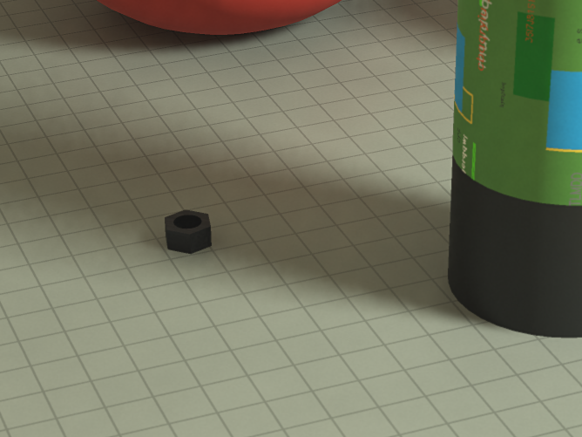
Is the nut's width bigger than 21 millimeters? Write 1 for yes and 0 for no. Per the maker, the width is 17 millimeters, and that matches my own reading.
0

